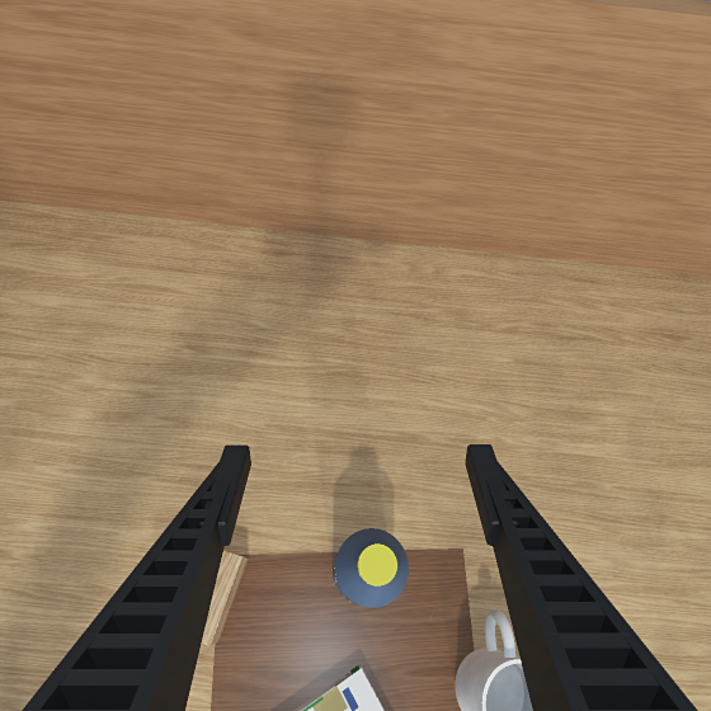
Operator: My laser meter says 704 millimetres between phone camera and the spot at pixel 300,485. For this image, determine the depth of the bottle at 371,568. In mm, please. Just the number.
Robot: 488
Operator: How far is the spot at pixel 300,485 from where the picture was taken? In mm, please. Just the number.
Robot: 704
